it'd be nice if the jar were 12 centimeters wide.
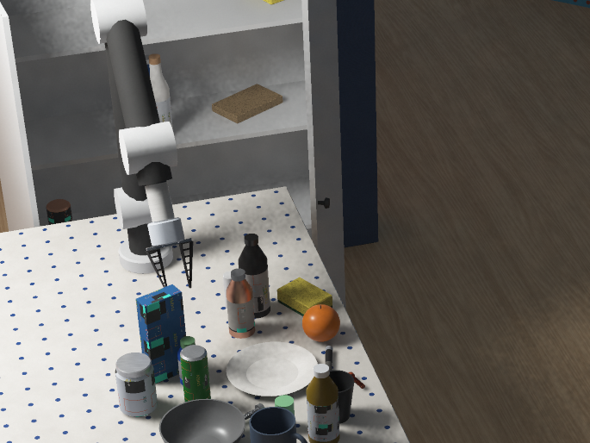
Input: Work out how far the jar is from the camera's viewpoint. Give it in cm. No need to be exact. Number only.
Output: 343
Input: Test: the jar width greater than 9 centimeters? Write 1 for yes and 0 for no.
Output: 0
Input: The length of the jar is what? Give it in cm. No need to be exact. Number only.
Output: 13
